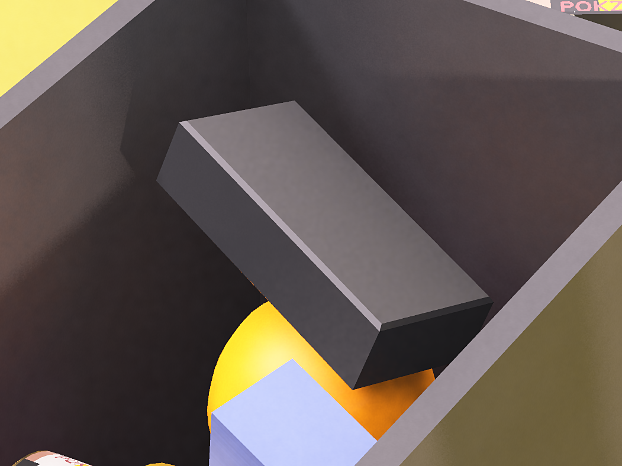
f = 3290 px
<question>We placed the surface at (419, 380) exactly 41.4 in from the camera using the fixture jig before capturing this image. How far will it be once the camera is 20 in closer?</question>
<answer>21.4 in.</answer>
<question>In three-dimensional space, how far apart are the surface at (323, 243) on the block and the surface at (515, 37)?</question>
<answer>4.1 in.</answer>
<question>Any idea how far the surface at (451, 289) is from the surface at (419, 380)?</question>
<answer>1.5 in.</answer>
